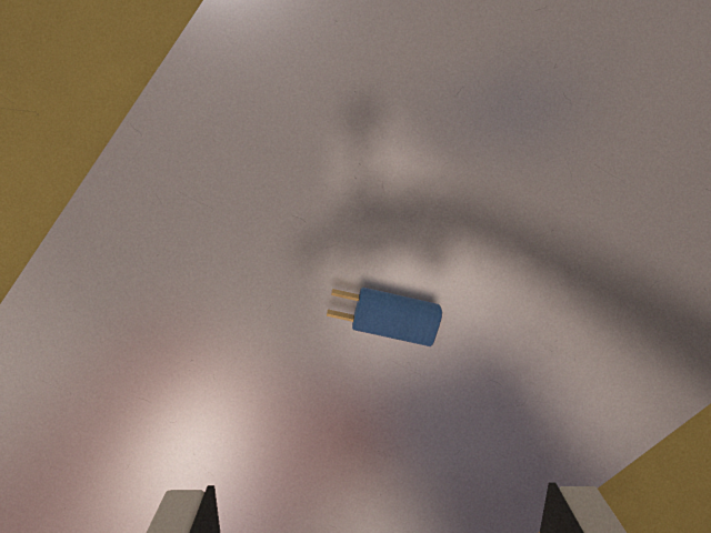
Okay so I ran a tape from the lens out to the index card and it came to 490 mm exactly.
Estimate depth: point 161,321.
Roughly 260 mm
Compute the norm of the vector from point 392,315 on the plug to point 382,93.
Roughly 114 mm
